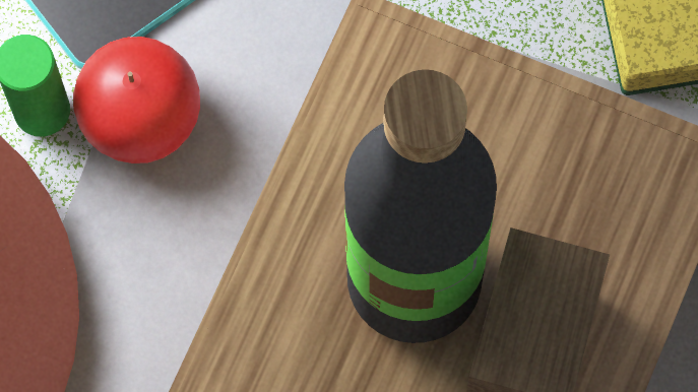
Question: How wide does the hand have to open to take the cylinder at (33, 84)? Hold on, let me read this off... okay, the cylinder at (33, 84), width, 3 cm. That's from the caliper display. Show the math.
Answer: Actual size = 3.0 cm (from the question)
No estimate is needed, so the answer is 3.0 cm.
